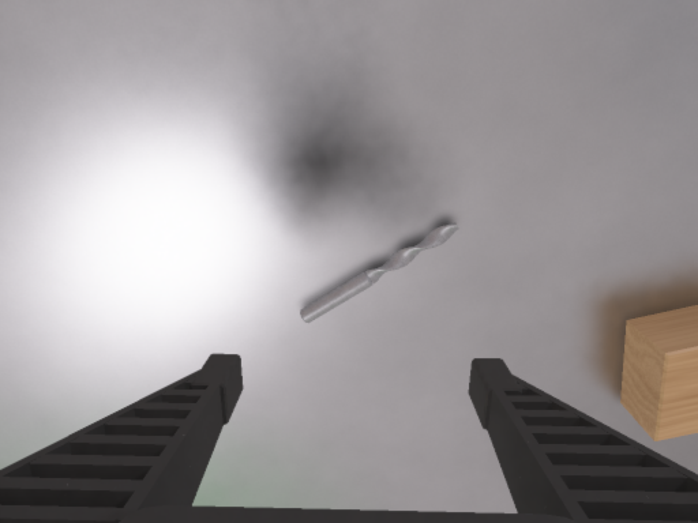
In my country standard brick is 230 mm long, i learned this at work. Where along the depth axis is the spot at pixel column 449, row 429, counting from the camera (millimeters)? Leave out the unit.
232

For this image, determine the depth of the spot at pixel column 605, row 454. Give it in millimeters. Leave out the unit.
86

